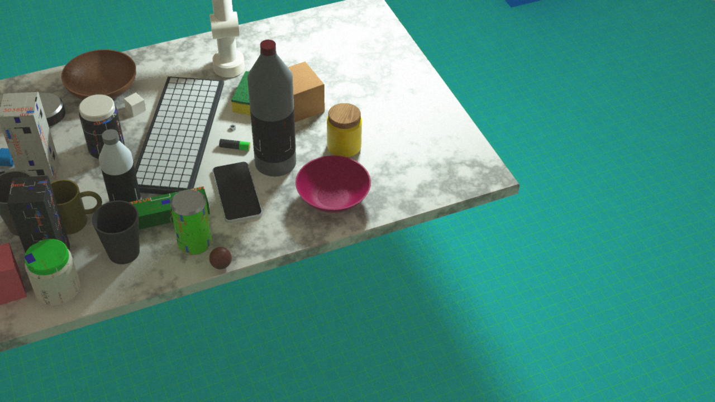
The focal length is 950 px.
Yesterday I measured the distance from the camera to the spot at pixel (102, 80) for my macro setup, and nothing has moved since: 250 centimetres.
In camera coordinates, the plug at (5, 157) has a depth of 227 centimetres.
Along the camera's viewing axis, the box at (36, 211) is 192 centimetres out.
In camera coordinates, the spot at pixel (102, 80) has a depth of 250 centimetres.
